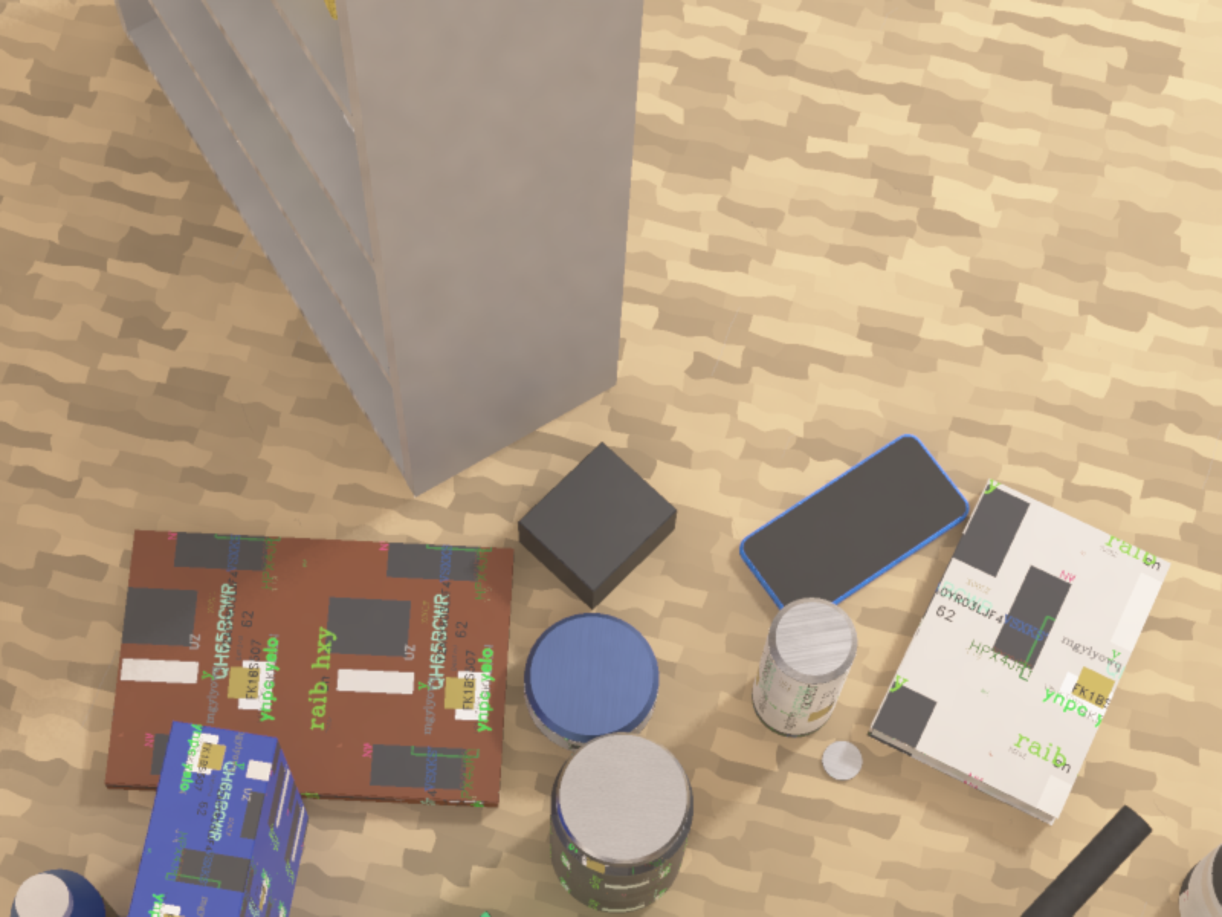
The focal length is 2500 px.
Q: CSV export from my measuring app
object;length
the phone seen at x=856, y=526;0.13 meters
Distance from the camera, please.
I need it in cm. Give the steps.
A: Physical span = 13.0 cm, as given
Edges: (763, 589), (943, 469)
Apparent span = √((943 − 763)² + (589 − 469)²) = 216 px
Distance = focal length × physical span ÷ apparent span = 2500 × 13.0 ÷ 216 = 150.5 cm
